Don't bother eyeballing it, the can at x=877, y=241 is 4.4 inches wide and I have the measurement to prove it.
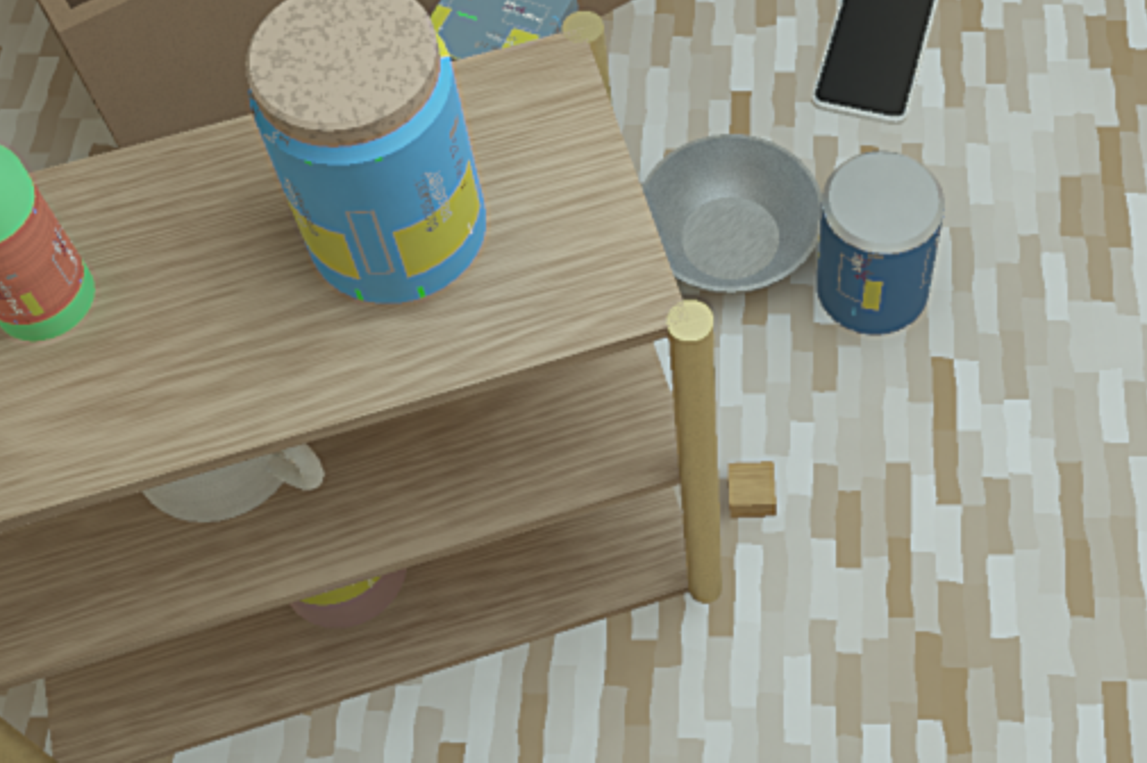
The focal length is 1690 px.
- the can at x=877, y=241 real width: 4.4 inches.
